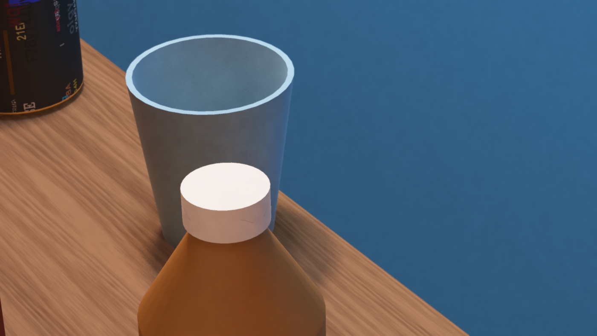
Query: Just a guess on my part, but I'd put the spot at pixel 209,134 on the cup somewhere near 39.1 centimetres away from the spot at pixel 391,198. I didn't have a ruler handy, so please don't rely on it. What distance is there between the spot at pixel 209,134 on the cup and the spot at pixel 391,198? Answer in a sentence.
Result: The segment joining the spot at pixel 209,134 on the cup and the spot at pixel 391,198 has a length of 51.5 centimetres.
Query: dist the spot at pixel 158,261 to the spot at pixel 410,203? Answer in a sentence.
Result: The distance from the spot at pixel 158,261 to the spot at pixel 410,203 is 46.1 centimetres.
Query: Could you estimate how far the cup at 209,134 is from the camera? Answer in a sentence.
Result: The distance from the camera to the cup at 209,134 is 77.6 centimetres.
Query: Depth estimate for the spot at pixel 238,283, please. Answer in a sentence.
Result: The range from the camera to the spot at pixel 238,283 is 56.1 centimetres.
